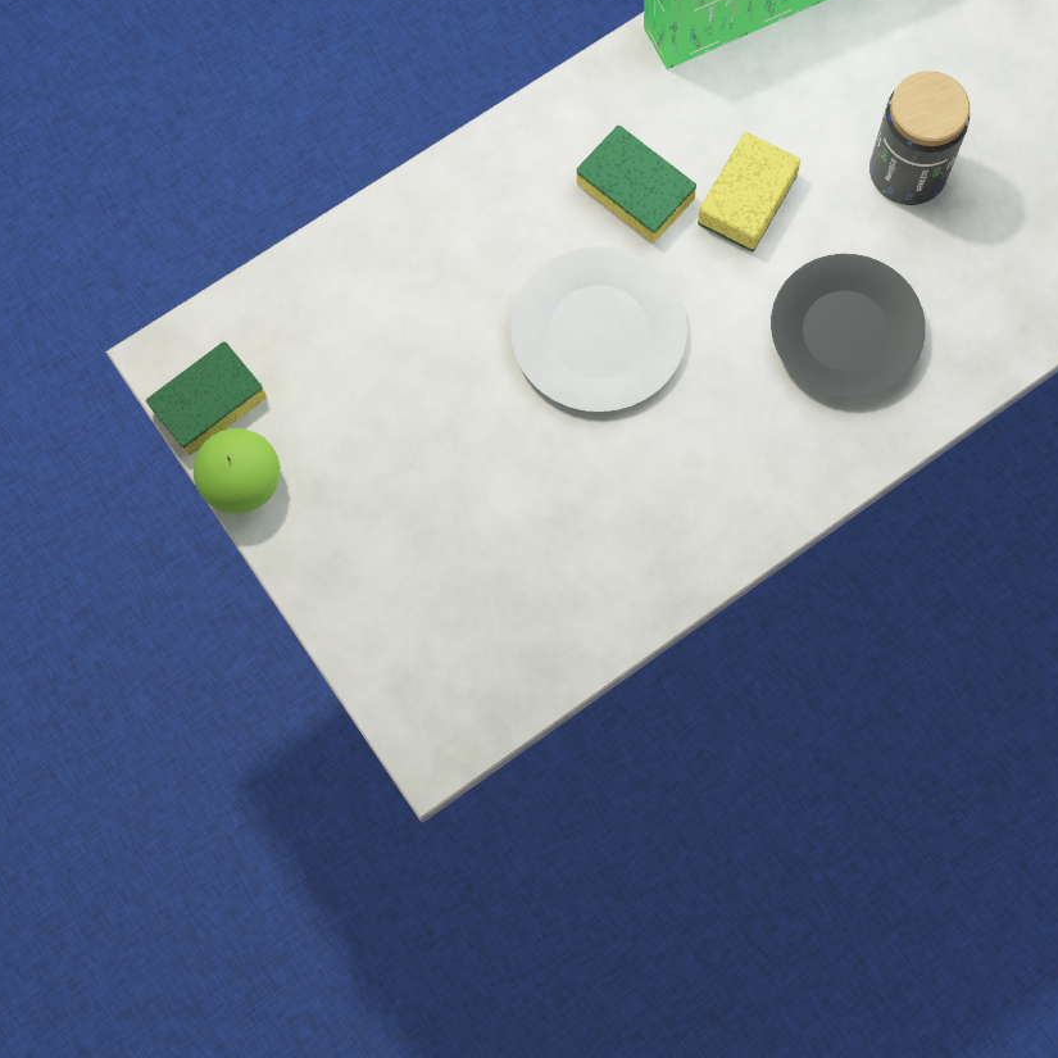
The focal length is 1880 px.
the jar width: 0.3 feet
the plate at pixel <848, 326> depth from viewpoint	7.2 feet
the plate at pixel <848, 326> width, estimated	0.6 feet
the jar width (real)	0.3 feet
